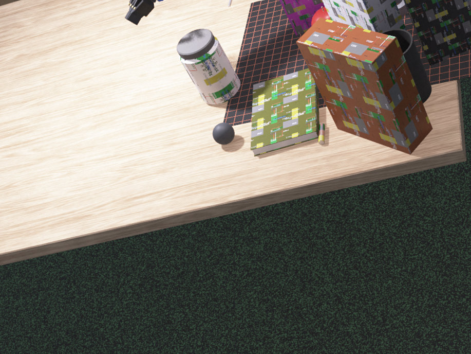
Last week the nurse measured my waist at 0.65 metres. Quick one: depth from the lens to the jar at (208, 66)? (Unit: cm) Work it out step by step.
Real size ≈ 7.6 cm
Opposite edges: (190, 76), (226, 56)
Size in the image = √((226 - 190)² + (76 - 56)²) = 41 px
Focal length ≈ 1070 px
Distance = focal length · real size / size in the image = 1070 · 7.6 / 41 = 198.3 cm
